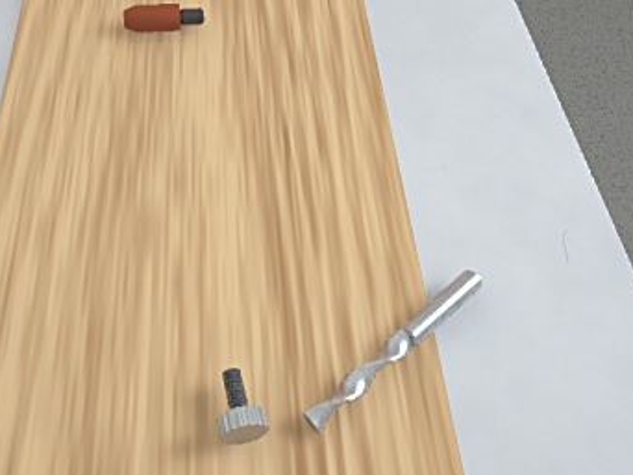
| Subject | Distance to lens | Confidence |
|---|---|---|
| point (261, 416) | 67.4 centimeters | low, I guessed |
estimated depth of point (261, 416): 27.6 centimeters
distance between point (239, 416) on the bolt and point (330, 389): 4.8 centimeters
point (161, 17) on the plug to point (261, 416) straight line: 25.1 centimeters
